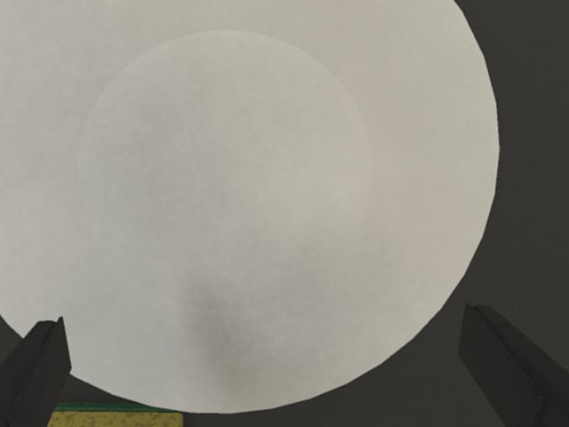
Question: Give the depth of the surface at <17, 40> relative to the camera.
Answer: Approximately 7.8 inches

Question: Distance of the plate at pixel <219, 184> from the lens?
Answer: Approximately 9.7 inches

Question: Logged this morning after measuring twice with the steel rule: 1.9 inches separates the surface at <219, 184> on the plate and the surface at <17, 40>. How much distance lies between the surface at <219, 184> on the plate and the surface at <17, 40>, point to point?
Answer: 1.9 inches

